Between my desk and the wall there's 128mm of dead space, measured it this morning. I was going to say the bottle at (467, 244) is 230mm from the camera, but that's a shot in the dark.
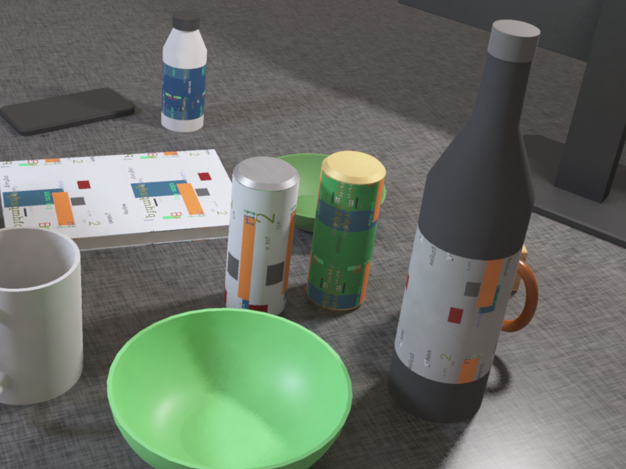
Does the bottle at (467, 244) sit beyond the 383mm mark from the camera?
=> Yes.
